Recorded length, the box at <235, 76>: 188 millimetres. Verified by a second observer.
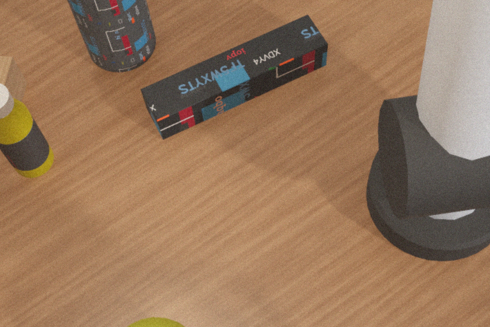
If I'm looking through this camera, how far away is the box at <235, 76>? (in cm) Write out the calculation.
Actual size = 18.8 cm (as stated)
Edges: (149, 115), (322, 36)
Size in the image = √((322 − 149)² + (115 − 36)²) = 190 px
Focal length ≈ 710 px
Distance from the camera = focal length × actual size ÷ size in the image = 710 × 18.8 ÷ 190 = 70.3 cm
